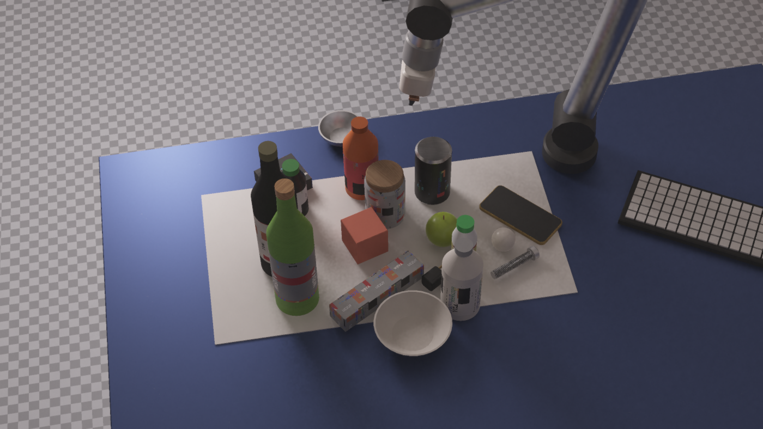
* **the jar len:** 0.12 meters
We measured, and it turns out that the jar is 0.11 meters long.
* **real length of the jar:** 0.11 meters
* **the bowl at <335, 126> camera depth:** 2.12 meters
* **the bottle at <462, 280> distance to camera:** 1.78 meters
